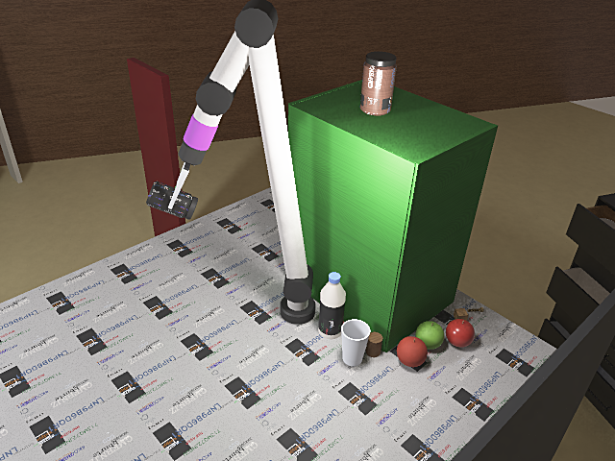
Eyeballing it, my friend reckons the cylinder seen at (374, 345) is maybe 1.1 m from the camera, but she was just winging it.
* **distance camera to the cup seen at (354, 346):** 1.35 m
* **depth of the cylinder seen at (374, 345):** 1.41 m
